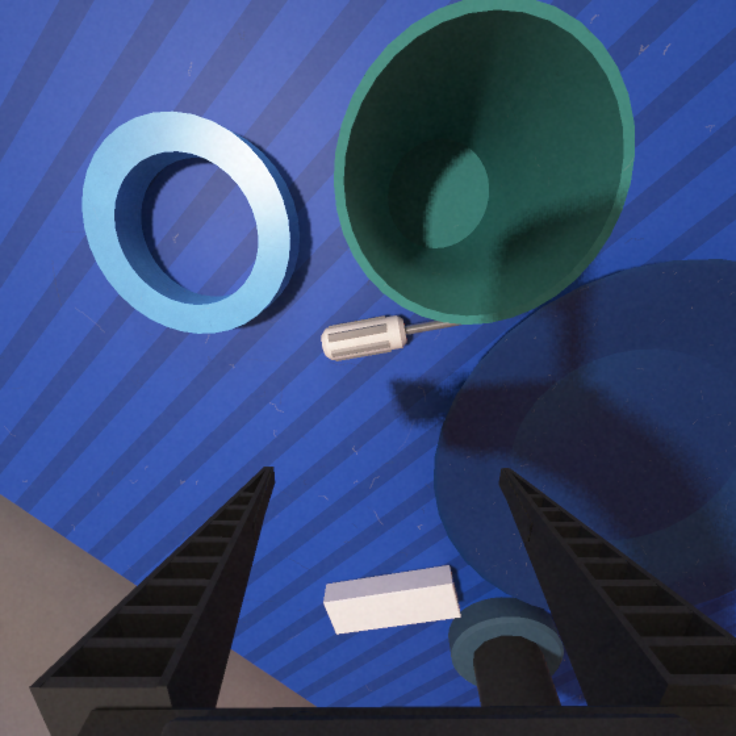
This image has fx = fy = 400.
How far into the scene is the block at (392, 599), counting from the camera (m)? I'd estimate 0.305 m.
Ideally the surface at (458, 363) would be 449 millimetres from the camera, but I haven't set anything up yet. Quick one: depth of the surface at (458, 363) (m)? Depth: 0.252 m.
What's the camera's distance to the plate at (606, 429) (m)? I'd say 0.259 m.
